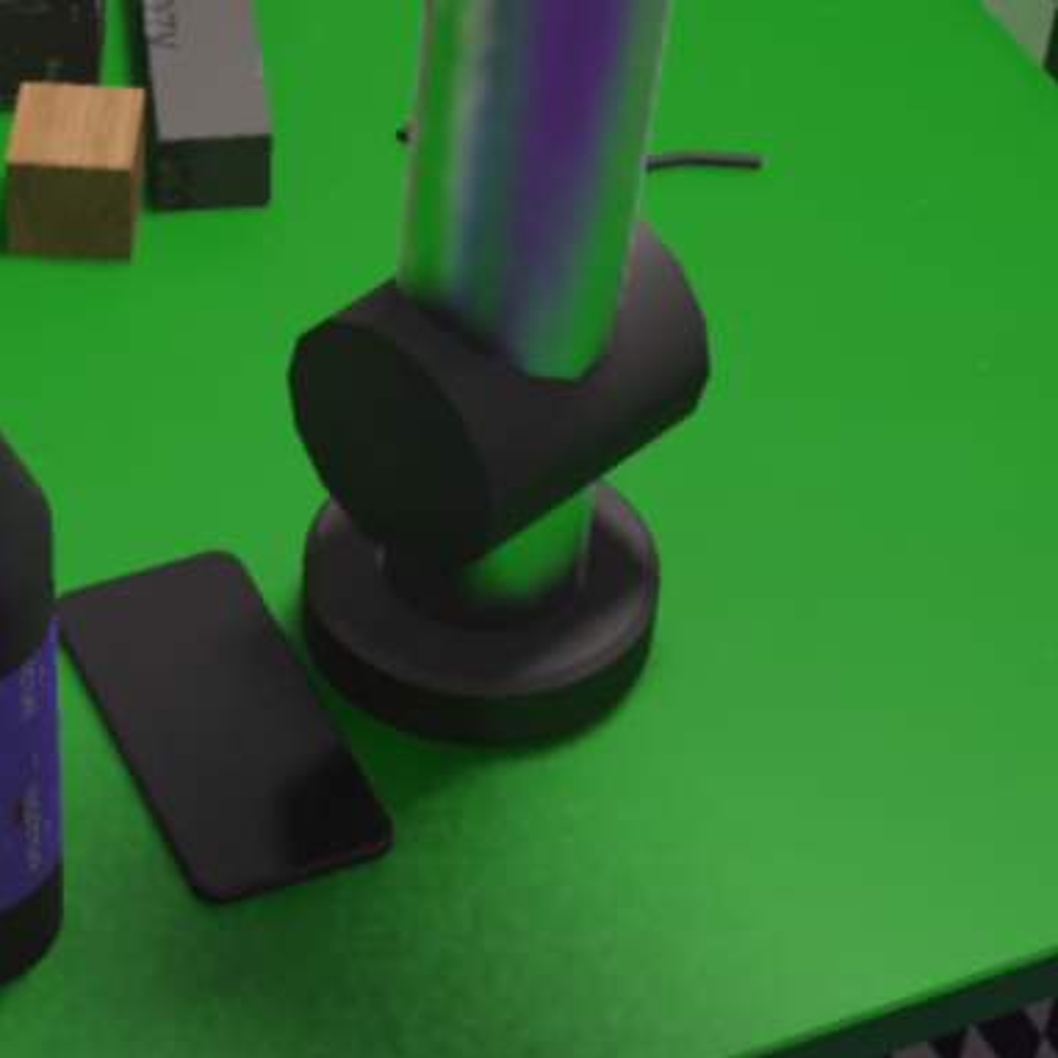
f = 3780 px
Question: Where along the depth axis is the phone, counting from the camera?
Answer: approximately 1.34 meters

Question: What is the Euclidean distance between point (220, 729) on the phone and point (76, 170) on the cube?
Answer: approximately 0.27 meters

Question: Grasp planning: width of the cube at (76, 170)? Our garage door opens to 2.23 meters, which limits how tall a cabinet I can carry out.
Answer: approximately 0.05 meters

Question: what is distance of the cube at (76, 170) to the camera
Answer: approximately 1.49 meters

